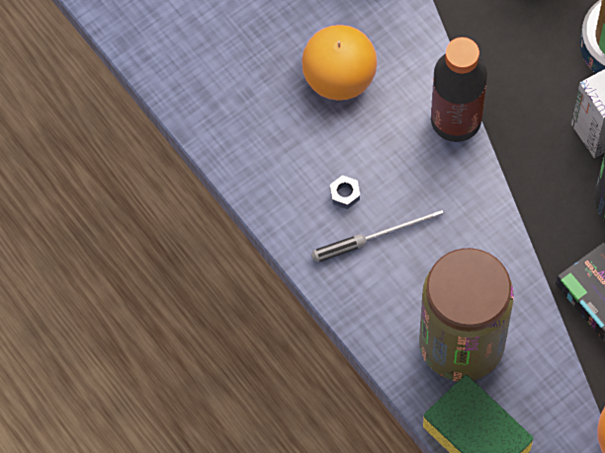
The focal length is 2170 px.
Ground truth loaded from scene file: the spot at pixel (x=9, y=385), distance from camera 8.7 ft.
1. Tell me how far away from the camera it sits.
From what you told me, 8.7 ft.
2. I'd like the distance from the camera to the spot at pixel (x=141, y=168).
9 ft.
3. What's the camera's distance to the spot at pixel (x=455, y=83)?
That's 6.4 ft.
